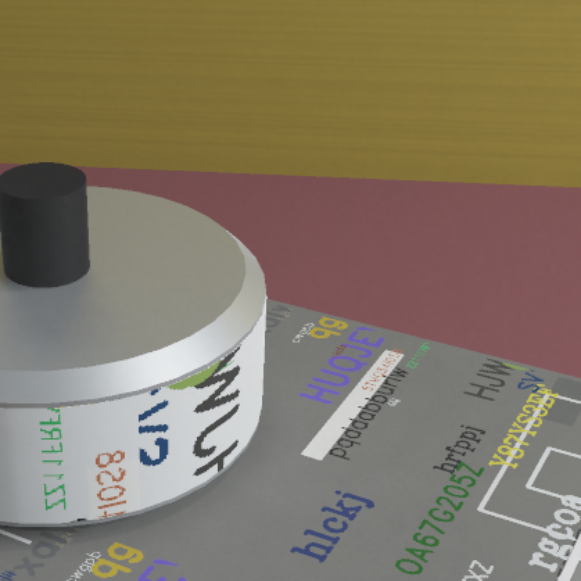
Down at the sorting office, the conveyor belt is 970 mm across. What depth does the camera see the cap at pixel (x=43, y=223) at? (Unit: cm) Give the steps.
Real span ≈ 2.4 cm
Edge pixels: (39, 162), (50, 288)
Apparent span = √((50 - 39)² + (288 - 162)²) = 126 px
Focal length ≈ 1290 px
Distance = focal length × real span / apparent span = 1290 × 2.4 / 126 = 24.6 cm
